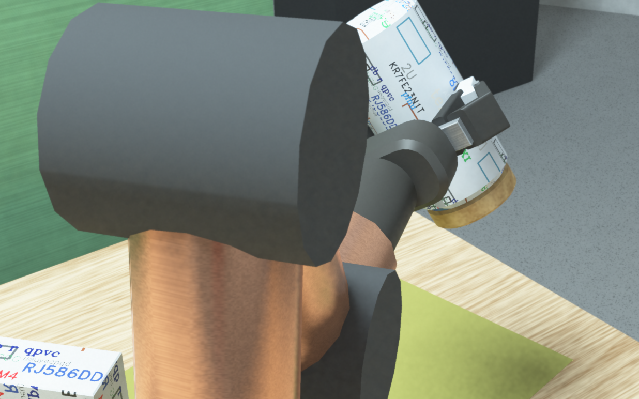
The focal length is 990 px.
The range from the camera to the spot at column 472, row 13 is 285.7 cm.
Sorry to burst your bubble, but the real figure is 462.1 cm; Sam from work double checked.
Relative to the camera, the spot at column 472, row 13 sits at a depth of 462.1 cm.
